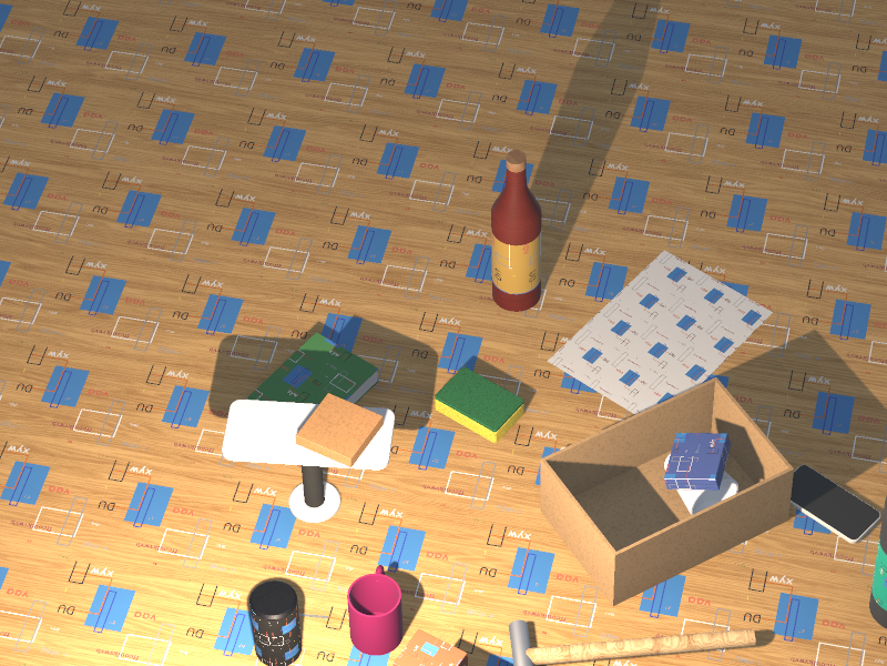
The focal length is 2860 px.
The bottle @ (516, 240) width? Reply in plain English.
For the bottle @ (516, 240), the width is 0.07 metres.

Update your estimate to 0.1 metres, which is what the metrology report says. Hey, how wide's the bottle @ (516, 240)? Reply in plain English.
Measured across, the bottle @ (516, 240) comes to 0.1 metres.

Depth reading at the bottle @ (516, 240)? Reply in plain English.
Measured from the camera, the bottle @ (516, 240) is 5.85 metres away.

